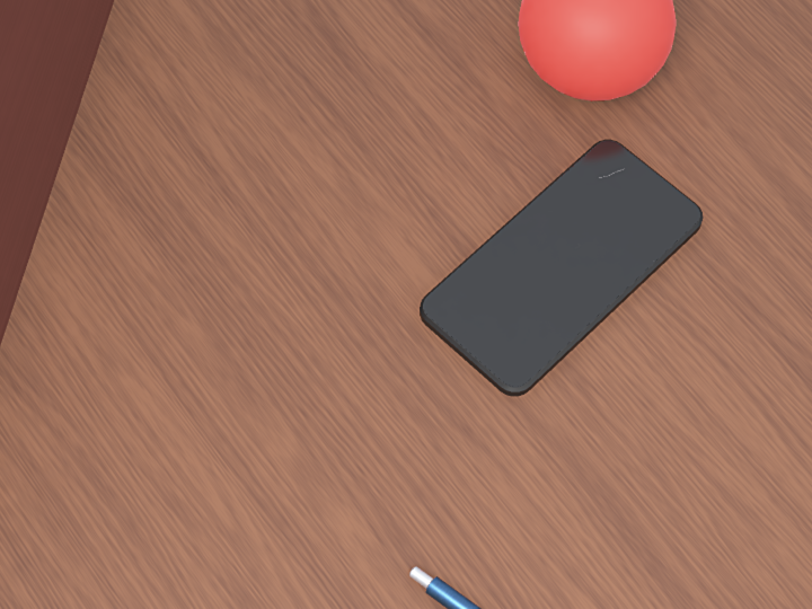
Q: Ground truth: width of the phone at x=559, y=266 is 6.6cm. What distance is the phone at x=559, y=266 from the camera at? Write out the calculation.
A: Actual size = 6.6 cm (from the question)
Endpoints: (514, 216), (608, 315)
Size in the image = sqrt((608 - 514)**2 + (315 - 216)**2) = 137 px
Focal length ~ 2000 px
Distance = focal length * actual size / size in the image = 2000 * 6.6 / 137 = 96.4 cm
